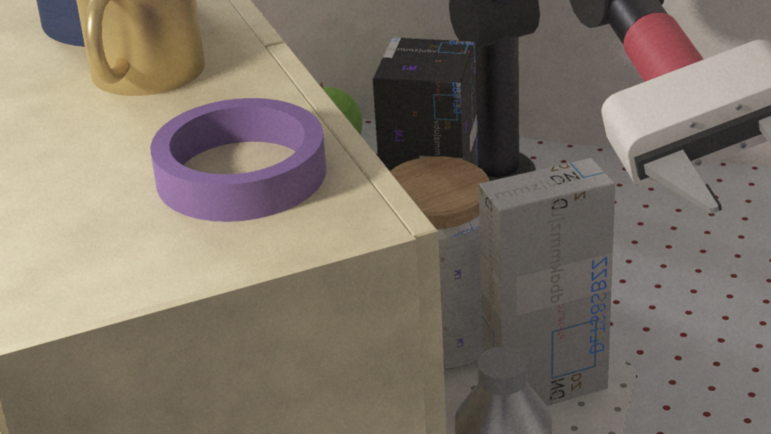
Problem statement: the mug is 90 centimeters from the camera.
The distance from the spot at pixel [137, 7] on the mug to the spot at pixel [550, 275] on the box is 34.6 centimeters.
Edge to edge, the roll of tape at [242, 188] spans 9.9 centimeters.
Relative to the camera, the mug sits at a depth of 90 centimeters.
